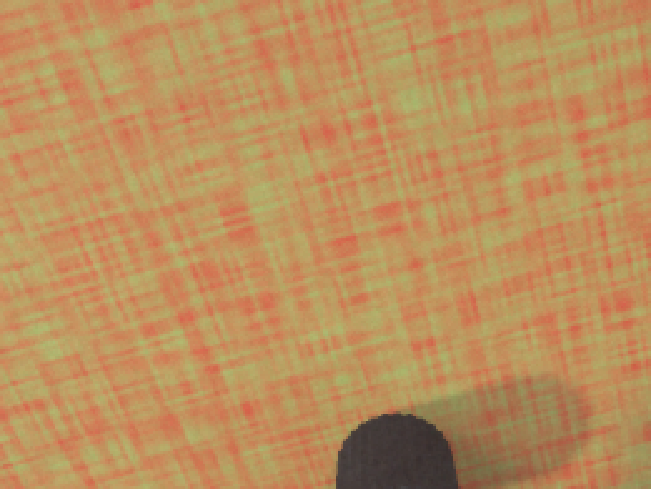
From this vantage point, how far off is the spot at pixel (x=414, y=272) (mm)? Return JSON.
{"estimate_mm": 113}
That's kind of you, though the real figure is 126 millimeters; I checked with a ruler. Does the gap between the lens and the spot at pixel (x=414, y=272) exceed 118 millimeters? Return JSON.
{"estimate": true}
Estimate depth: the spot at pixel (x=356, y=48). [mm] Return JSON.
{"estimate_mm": 117}
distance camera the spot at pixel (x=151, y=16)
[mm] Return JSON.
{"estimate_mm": 117}
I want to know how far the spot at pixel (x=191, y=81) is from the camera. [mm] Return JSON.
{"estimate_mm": 119}
